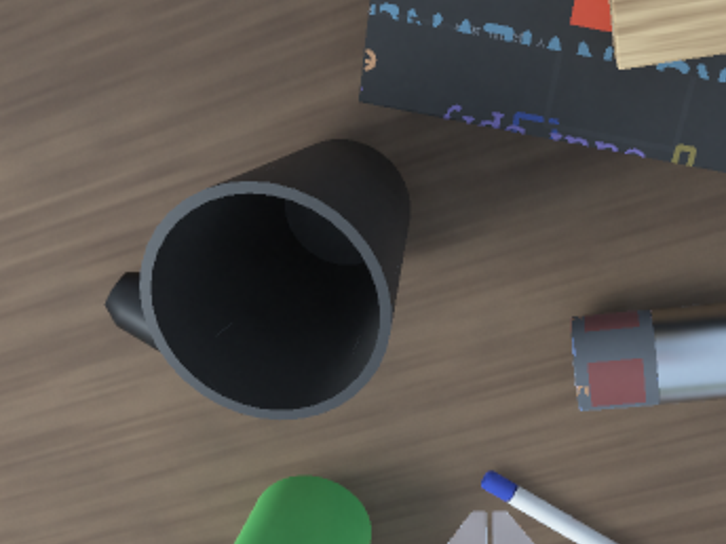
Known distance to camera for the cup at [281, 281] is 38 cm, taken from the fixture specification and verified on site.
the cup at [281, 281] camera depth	38 cm
